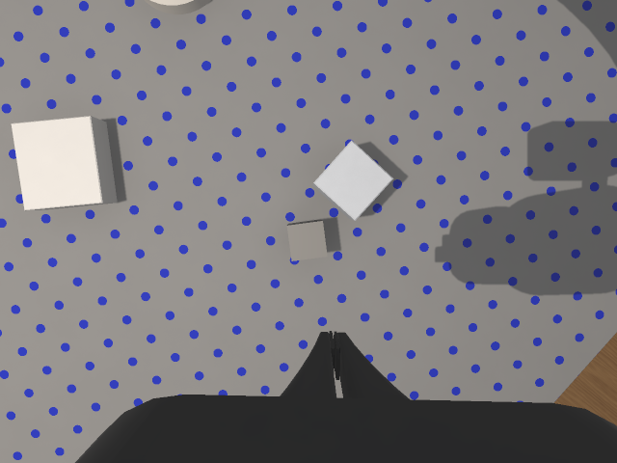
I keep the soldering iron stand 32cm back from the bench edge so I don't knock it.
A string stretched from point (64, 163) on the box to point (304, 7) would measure 26.5cm.
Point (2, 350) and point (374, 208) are 40cm apart.
